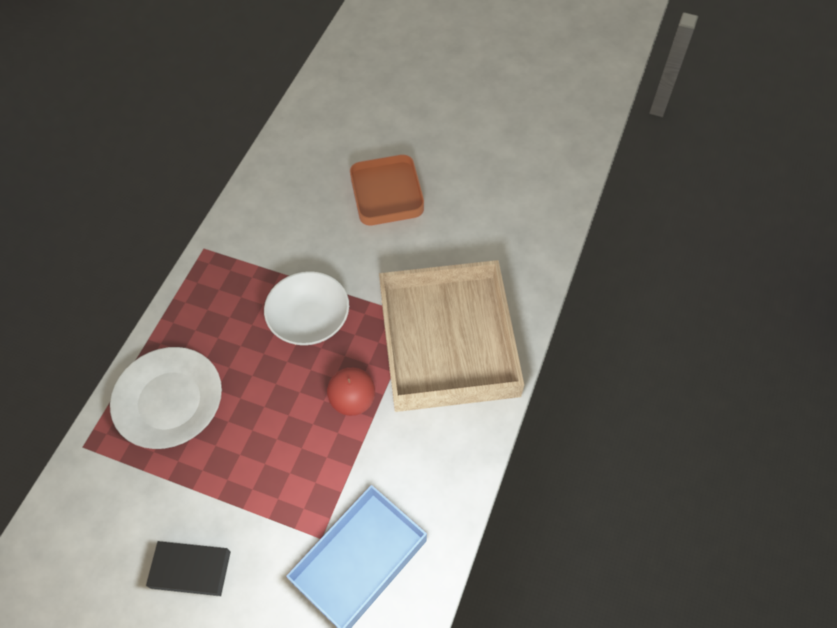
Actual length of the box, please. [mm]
Maybe 113mm.
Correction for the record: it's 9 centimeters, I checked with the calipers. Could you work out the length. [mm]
It's 90mm.
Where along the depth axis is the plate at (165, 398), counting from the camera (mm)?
The depth is 1065mm.
